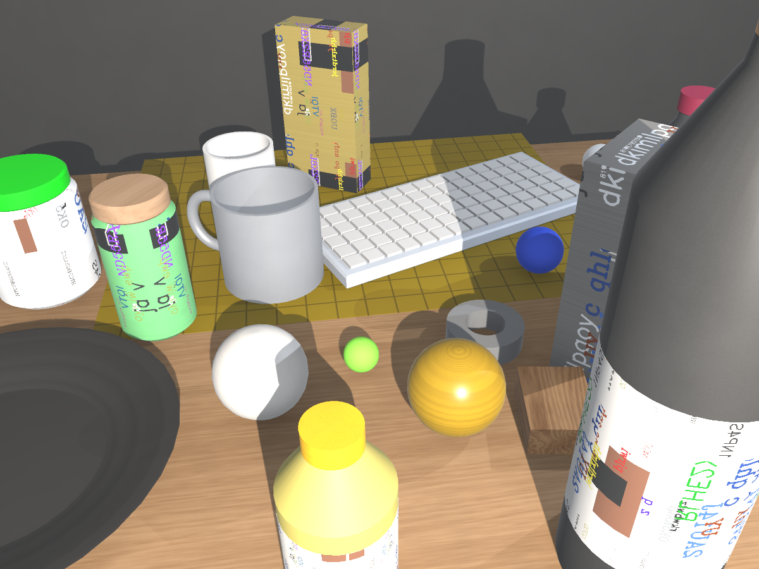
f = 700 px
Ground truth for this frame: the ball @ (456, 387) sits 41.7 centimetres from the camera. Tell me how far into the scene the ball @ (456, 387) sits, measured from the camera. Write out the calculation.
Distance = 41.7 cm (given)
So the depth is 41.7 cm.
